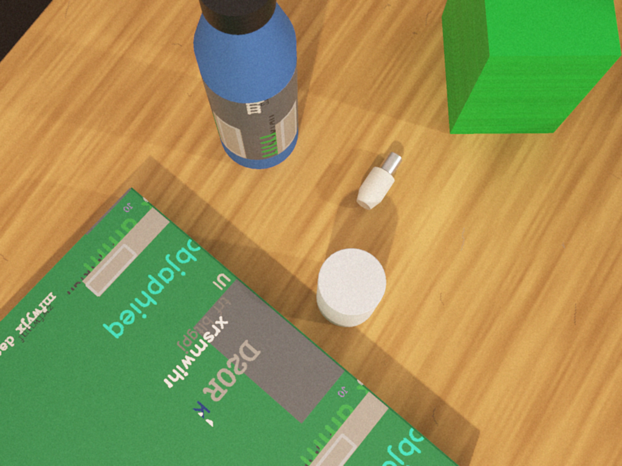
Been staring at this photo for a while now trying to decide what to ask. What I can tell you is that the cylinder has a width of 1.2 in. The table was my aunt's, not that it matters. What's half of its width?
0.6 in

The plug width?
about 0.5 in

